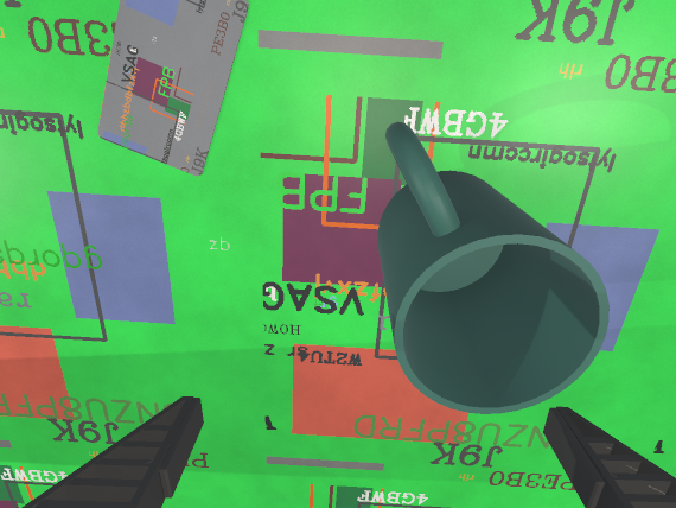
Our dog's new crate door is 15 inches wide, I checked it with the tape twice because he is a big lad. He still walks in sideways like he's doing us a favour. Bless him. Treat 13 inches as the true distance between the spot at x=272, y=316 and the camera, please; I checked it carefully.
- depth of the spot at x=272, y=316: 13 inches
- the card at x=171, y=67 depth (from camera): 10 inches
